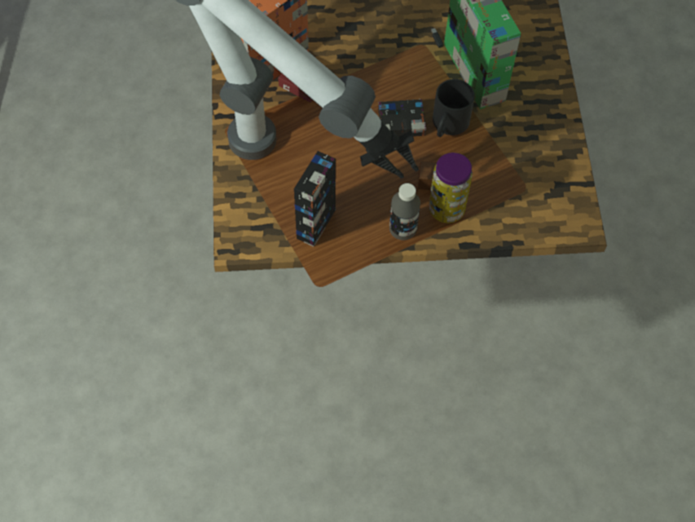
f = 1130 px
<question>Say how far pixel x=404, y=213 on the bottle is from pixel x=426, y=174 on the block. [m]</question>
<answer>0.14 m</answer>
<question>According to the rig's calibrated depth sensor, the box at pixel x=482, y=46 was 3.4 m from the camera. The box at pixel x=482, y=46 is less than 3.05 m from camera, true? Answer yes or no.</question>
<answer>no</answer>
